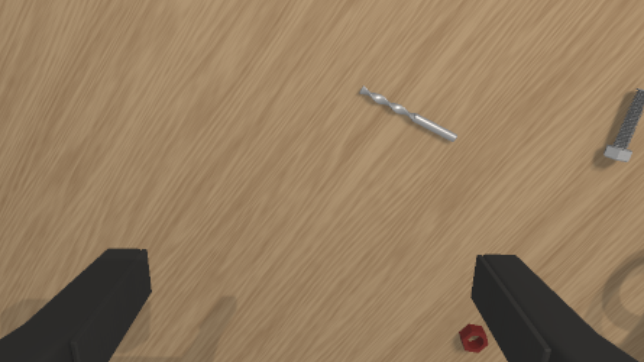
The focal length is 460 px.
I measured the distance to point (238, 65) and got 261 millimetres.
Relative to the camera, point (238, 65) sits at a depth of 261 millimetres.
